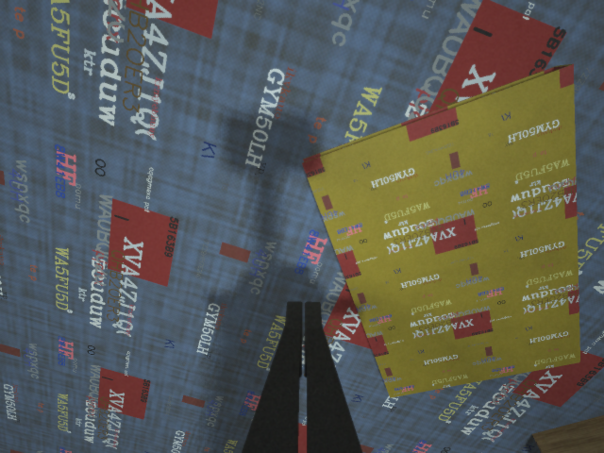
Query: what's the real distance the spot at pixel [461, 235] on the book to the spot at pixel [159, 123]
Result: 181 mm
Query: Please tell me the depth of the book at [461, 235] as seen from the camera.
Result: 170 mm
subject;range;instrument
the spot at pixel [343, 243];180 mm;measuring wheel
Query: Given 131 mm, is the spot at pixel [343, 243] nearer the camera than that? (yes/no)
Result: No
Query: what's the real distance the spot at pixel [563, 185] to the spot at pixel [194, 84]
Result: 202 mm
